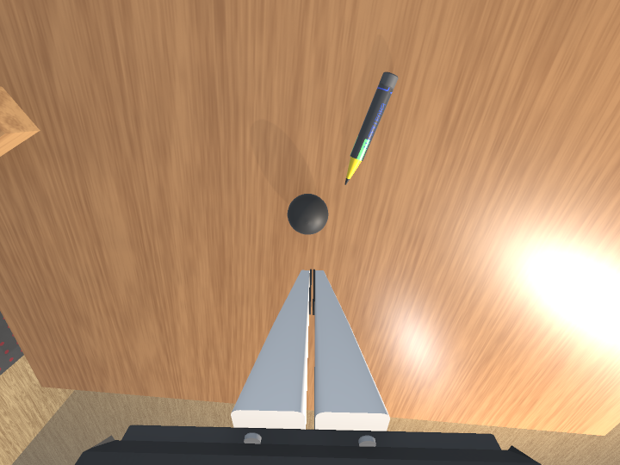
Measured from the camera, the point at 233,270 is 32.9 cm away.
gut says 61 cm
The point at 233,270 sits 32.9 cm from the camera.
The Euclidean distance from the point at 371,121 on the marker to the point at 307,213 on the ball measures 10.3 cm.
